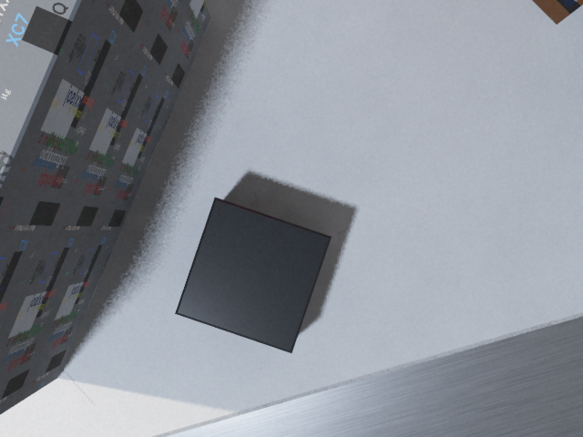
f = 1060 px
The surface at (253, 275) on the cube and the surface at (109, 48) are 12.7 cm apart.
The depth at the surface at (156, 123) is 40.5 cm.
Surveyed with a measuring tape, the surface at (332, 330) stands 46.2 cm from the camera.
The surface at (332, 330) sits 46.2 cm from the camera.
